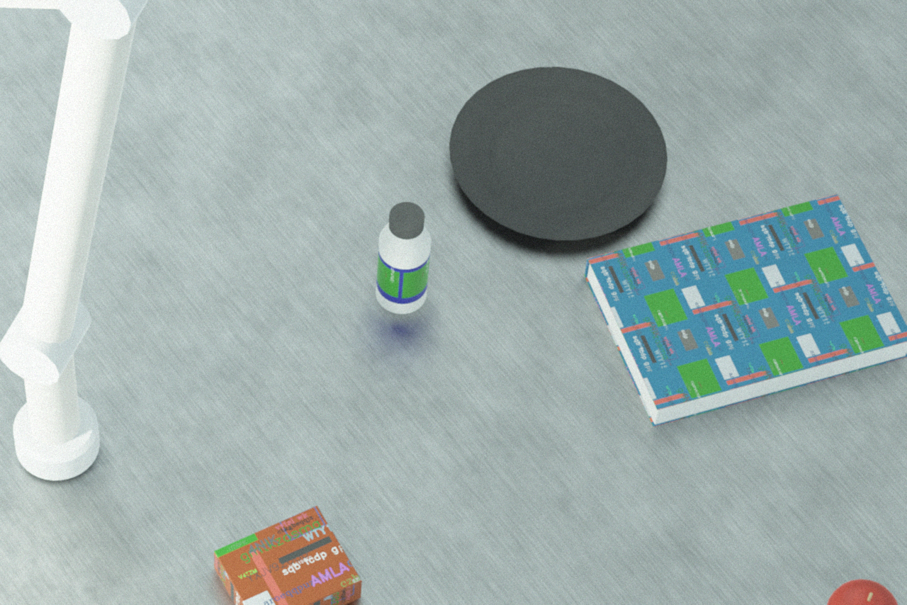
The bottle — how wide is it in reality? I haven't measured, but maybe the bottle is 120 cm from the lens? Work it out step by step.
Distance from the camera ≈ 231.7 cm
Endpoints: (377, 255), (428, 259)
Apparent size = √((428 − 377)² + (259 − 255)²) = 51 px
Focal length ≈ 2730 px
True size = distance from the camera × apparent size ÷ focal length = 231.7 × 51 ÷ 2730 = 4.3 cm
